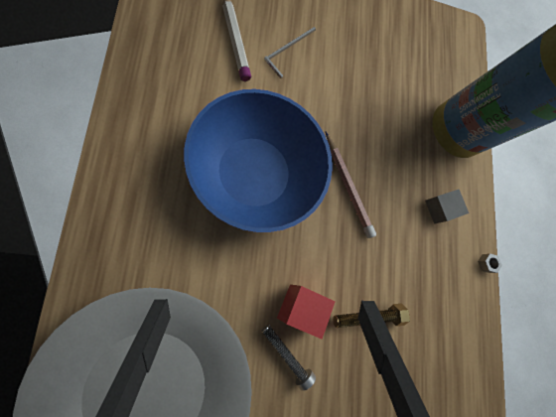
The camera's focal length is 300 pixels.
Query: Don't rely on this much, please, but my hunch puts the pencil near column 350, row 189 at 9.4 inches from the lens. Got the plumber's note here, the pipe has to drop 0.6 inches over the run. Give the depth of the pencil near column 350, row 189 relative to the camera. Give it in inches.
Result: The depth of the pencil near column 350, row 189 is 10.3 inches.
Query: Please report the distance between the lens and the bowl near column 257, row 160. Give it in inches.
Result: The bowl near column 257, row 160 sits 9.9 inches from the camera.
